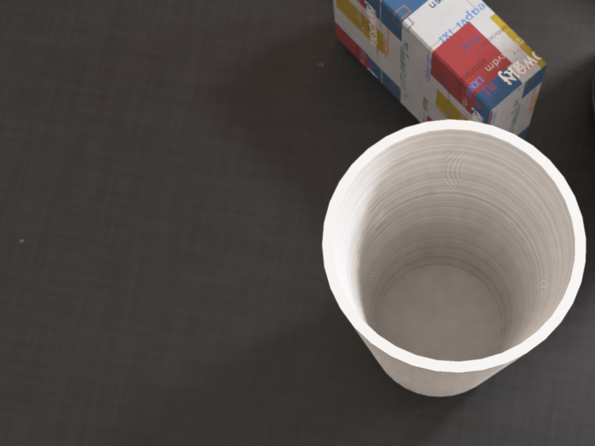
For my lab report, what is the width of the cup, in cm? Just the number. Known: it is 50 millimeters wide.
5

